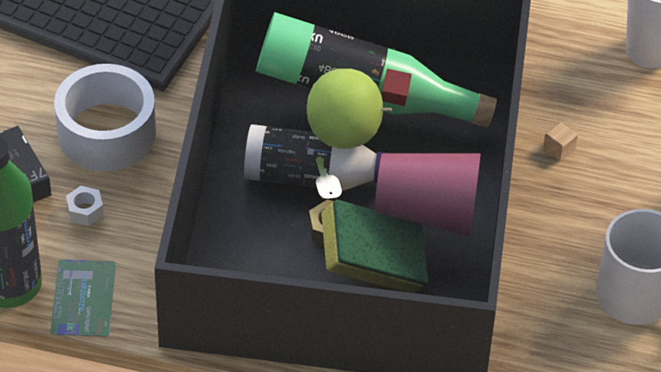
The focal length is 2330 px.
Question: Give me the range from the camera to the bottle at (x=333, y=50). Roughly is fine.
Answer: 2.2 m

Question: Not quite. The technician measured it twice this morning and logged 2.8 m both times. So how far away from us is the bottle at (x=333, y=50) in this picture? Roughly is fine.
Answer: 2.8 m

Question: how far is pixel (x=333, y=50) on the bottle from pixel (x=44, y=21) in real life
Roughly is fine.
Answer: 0.4 m

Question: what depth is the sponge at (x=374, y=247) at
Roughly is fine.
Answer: 2.7 m

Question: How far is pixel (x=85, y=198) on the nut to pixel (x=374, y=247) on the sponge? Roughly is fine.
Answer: 0.4 m

